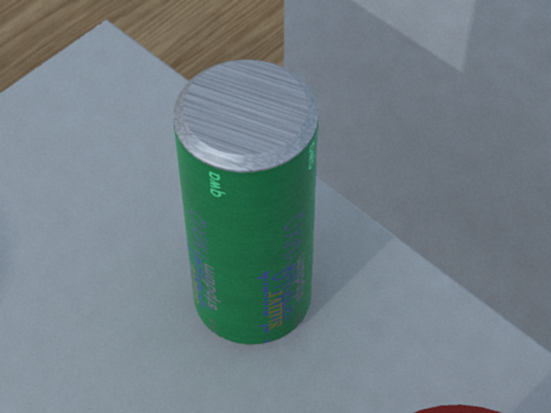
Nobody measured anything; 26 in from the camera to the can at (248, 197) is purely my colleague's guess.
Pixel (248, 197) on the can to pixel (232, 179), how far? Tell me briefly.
Straight-line distance, pixel (248, 197) on the can to pixel (232, 179): 0.5 in.
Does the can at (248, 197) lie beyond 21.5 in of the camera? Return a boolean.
false
